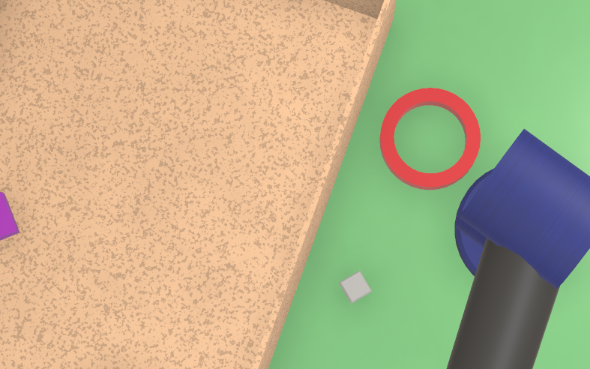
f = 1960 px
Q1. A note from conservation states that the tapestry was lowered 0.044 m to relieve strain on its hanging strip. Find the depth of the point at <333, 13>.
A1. Approximately 2.1 m.

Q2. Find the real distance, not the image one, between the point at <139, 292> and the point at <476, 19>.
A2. Approximately 0.5 m.

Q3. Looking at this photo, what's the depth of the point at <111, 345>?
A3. It's roughly 2 m from the lens.

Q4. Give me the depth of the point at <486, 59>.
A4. That's 2.1 m.

